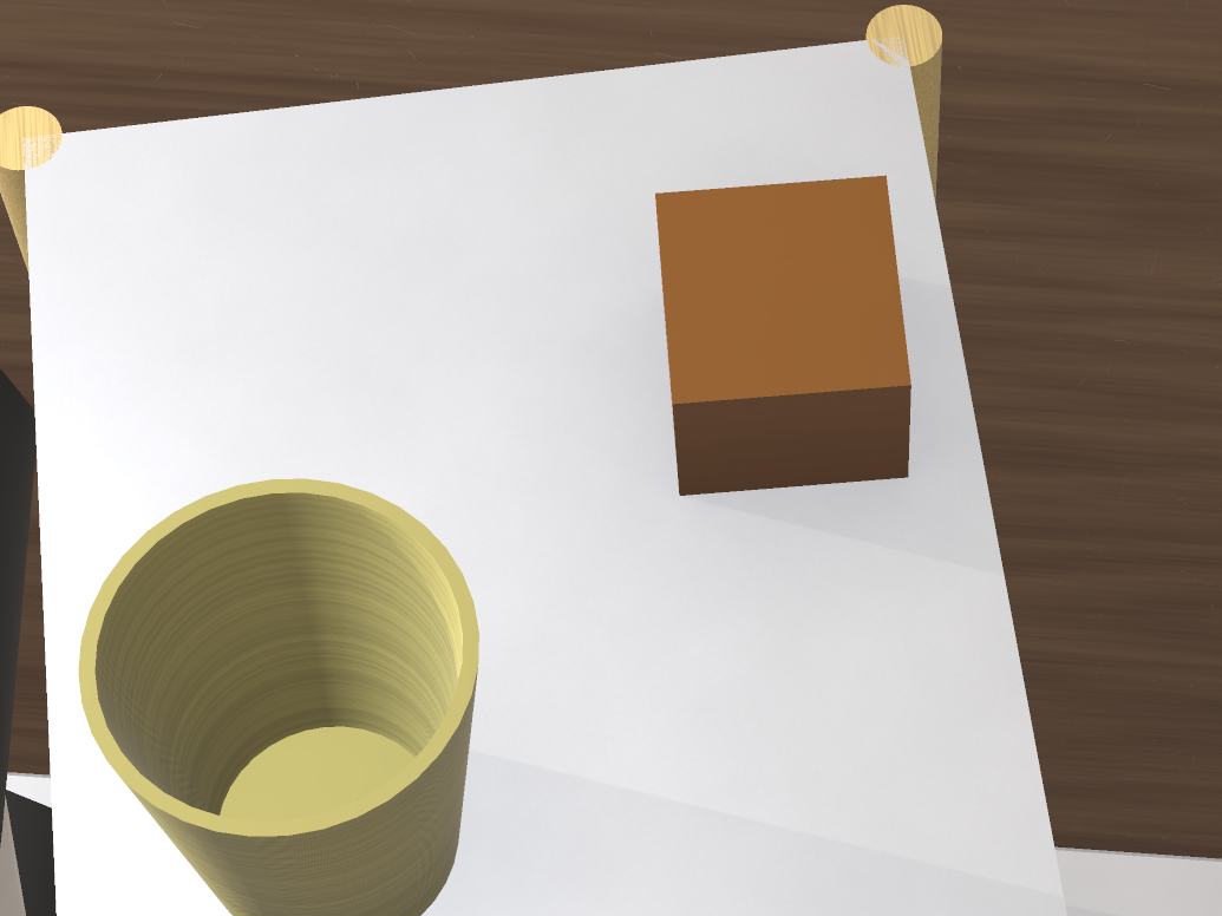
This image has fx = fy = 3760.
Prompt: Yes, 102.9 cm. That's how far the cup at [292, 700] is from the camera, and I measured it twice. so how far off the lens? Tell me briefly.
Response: 102.9 cm, going by the figure you gave.

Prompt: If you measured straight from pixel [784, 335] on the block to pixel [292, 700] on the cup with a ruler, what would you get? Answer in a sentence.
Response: It comes to 16.9 cm.

